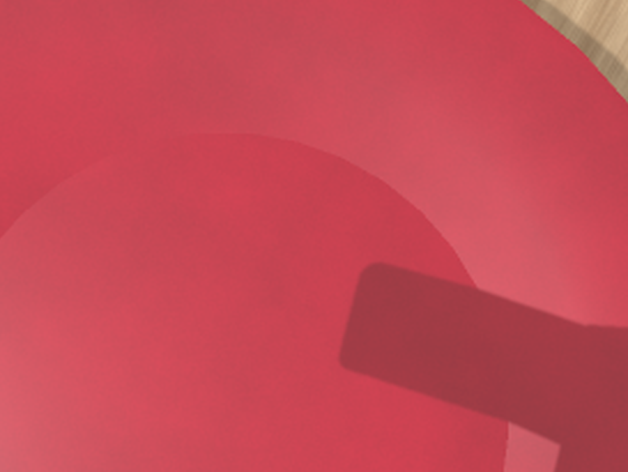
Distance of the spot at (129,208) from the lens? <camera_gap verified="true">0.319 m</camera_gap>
0.319 m
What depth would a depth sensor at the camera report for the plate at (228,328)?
0.316 m
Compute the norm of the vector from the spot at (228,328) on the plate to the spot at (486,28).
0.132 m
